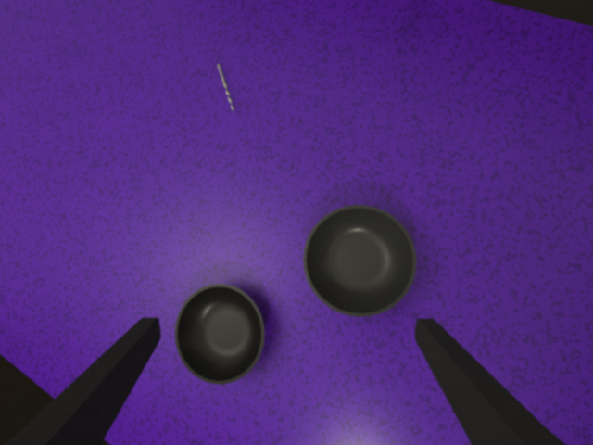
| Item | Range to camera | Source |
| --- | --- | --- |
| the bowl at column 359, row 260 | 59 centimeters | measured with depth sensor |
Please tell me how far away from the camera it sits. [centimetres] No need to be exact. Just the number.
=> 59
